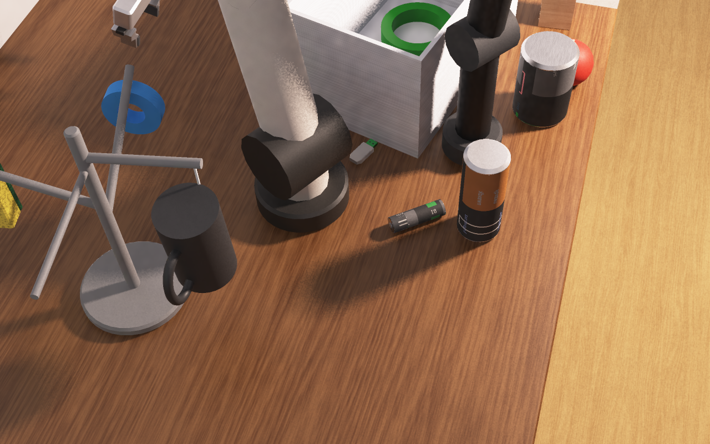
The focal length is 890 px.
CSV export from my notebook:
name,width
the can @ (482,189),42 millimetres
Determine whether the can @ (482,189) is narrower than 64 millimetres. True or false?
true
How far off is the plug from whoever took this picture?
about 966 millimetres
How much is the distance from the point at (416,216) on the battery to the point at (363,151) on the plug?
about 111 millimetres
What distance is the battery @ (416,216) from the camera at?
about 898 millimetres
